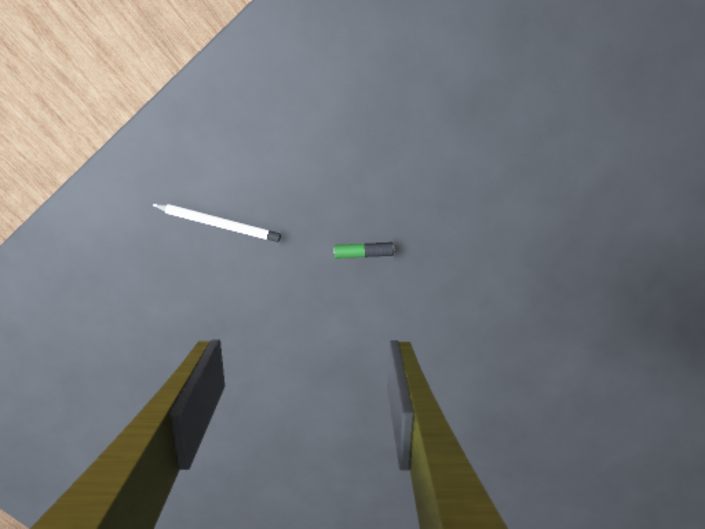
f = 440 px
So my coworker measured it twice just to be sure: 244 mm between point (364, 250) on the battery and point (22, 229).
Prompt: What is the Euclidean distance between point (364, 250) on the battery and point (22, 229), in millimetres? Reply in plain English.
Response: Straight line: 244 mm.

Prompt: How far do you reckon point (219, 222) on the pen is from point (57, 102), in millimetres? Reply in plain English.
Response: It comes to 1024 mm.

